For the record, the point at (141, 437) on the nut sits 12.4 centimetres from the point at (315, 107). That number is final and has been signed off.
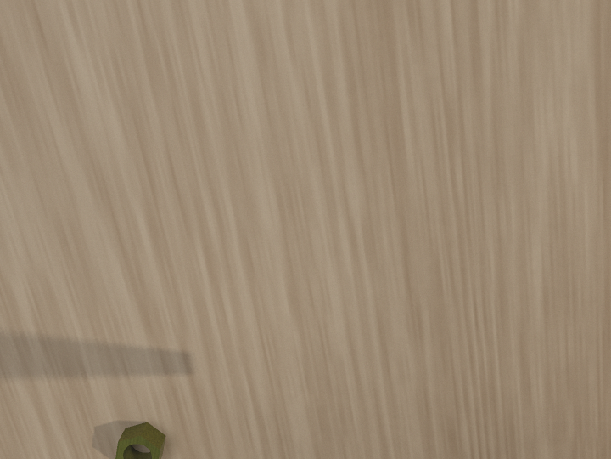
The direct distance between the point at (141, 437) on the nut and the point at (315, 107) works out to 12.4 centimetres.
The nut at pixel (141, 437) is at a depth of 17.3 centimetres.
